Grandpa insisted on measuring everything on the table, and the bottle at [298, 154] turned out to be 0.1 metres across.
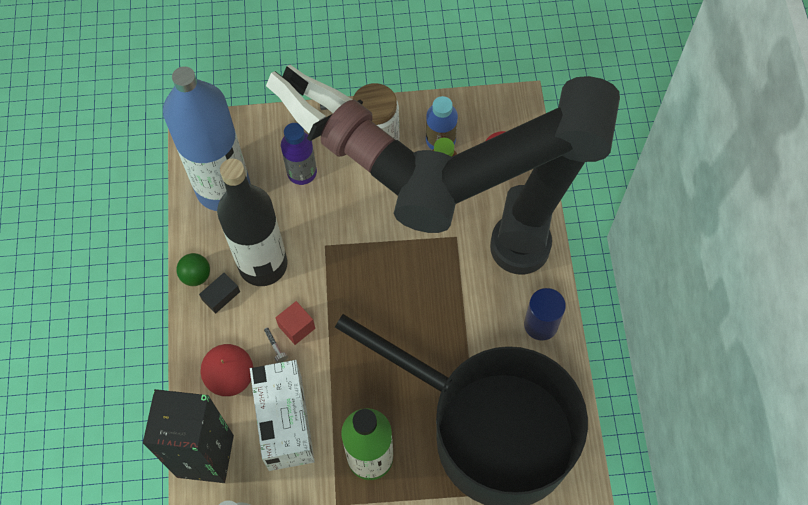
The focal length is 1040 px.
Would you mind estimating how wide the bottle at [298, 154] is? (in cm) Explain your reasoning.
Real size ≈ 10.0 cm (from the question)
There's nothing to calculate: the width is 10.0 cm.
